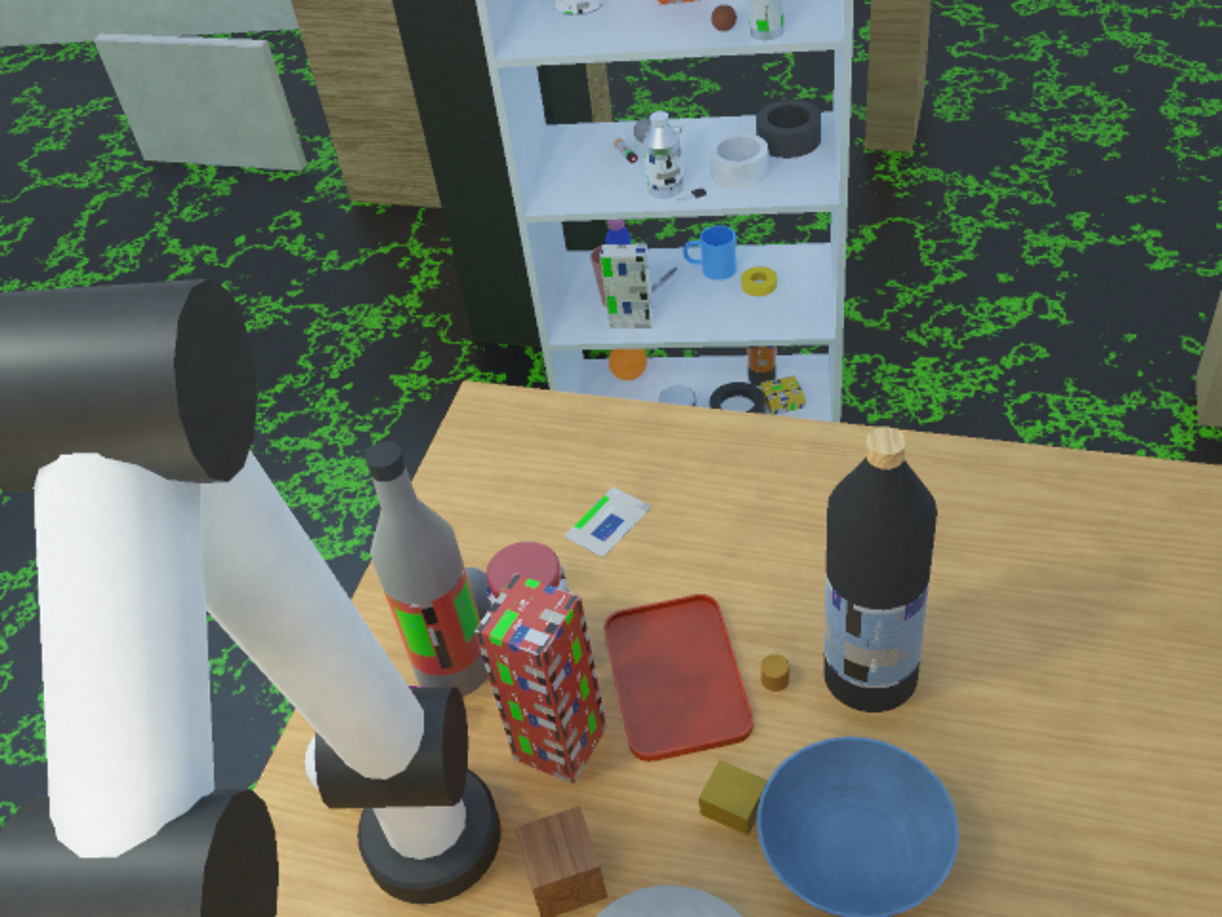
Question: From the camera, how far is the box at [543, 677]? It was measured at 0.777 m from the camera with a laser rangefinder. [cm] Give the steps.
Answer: Depth = 77.7 cm (your figure)
No estimate is needed, so the answer is 77.7 cm.
